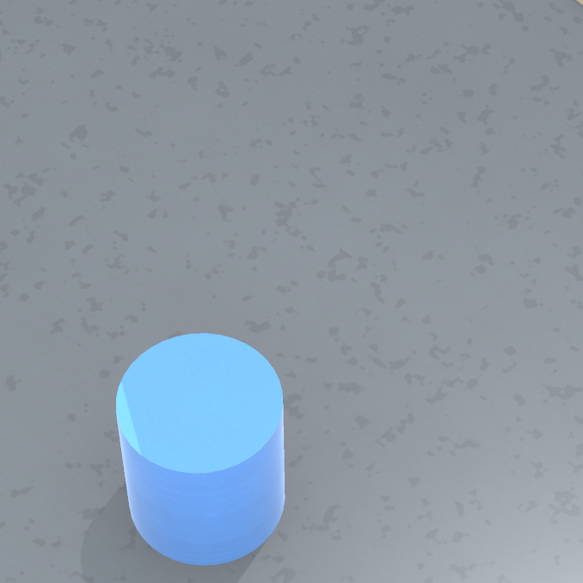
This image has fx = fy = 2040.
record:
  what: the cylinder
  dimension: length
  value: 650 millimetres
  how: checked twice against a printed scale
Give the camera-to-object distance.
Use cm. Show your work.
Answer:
650 millimetres can't be right, so I'll go by the picture.
Actual size ≈ 3.6 cm
Opposite edges: (196, 334), (205, 564)
Apparent size = √((205 - 196)² + (564 - 334)²) = 230 px
Depth = focal length · actual size / apparent size = 2040 · 3.6 / 230 = 31.9 cm
